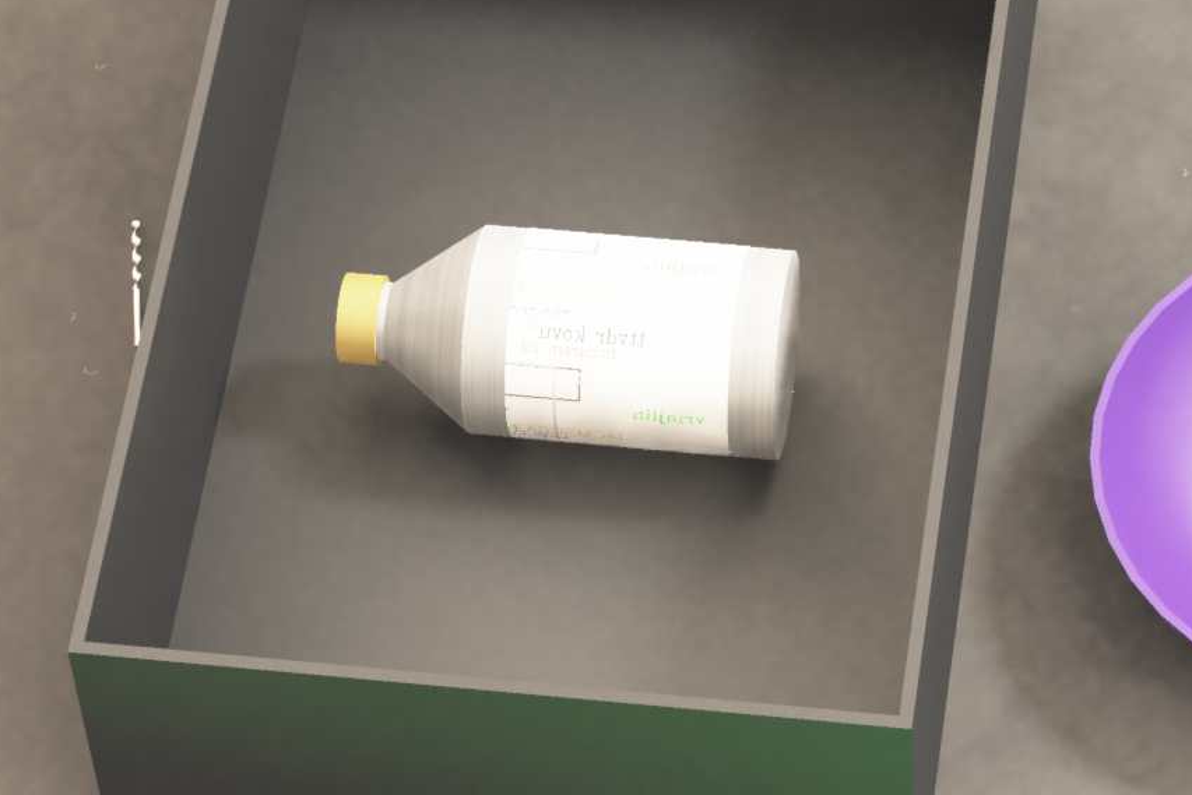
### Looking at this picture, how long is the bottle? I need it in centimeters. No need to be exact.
Approximately 15cm.

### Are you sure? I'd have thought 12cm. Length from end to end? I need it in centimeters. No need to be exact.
Approximately 15cm.

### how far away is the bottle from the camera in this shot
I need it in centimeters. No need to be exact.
Approximately 206cm.

